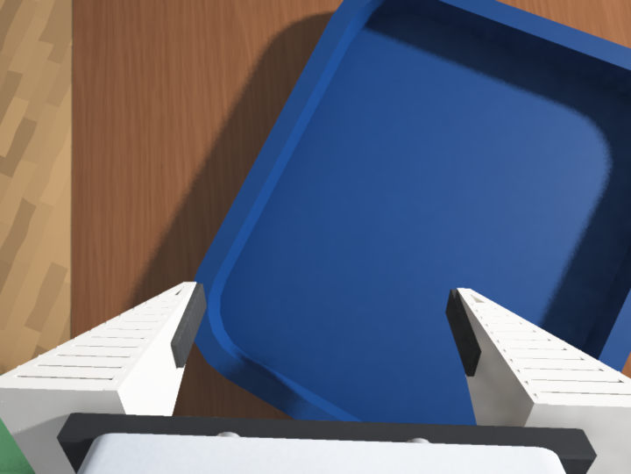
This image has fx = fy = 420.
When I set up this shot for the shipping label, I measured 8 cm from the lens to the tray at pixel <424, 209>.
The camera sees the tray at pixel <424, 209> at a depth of 8 cm.
